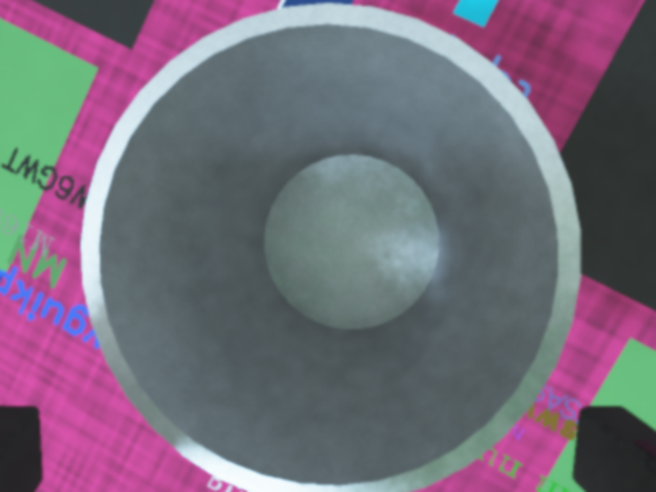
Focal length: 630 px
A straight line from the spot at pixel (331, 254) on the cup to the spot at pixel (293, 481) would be 83 millimeters long.
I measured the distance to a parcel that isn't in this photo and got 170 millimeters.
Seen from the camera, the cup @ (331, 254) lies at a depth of 174 millimeters.
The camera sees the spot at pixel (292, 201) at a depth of 175 millimeters.
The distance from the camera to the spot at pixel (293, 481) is 99 millimeters.
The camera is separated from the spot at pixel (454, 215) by 150 millimeters.
